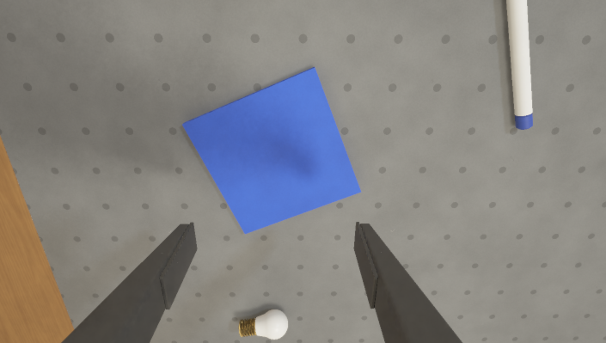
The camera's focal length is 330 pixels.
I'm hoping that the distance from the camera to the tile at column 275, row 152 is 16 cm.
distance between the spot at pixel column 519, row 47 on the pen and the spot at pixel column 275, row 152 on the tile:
16 cm.
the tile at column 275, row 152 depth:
22 cm.
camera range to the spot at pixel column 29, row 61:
19 cm.
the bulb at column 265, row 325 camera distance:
26 cm.
